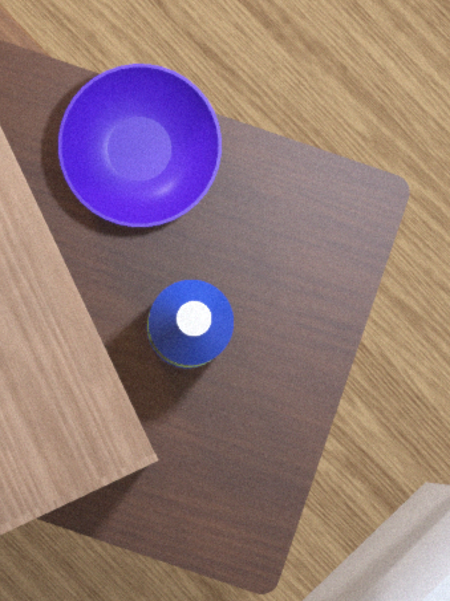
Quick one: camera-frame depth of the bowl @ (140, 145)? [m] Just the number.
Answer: 4.15
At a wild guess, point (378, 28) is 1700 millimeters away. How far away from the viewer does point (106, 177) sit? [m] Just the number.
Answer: 4.15
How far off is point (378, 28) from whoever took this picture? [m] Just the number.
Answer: 4.87
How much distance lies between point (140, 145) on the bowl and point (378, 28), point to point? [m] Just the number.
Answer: 0.78
